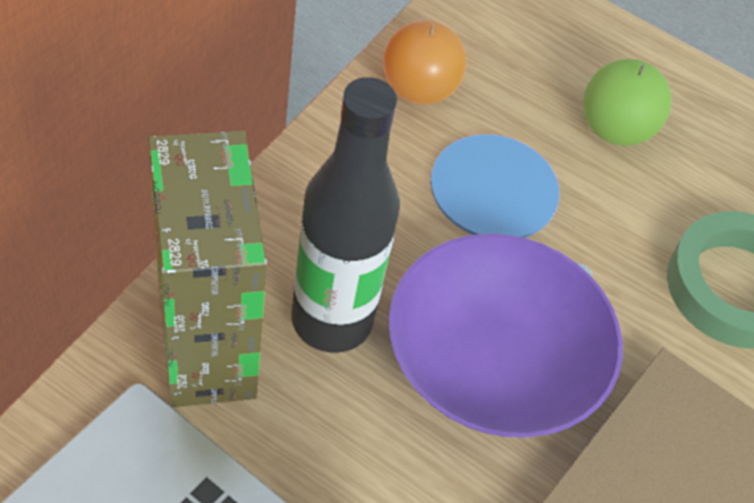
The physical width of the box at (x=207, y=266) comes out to 6.1 centimetres.
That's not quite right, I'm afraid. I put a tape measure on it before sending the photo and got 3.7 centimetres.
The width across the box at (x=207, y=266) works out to 3.7 centimetres.
